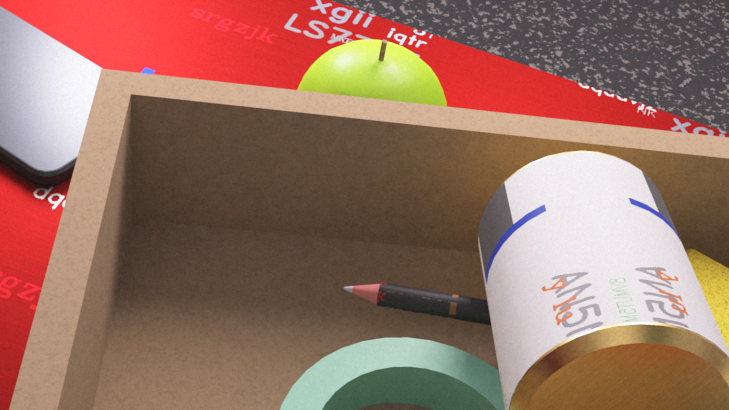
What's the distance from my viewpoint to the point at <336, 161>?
About 461 millimetres
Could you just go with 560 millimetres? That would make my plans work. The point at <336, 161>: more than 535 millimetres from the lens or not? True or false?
False
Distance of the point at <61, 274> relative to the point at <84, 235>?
About 19 millimetres
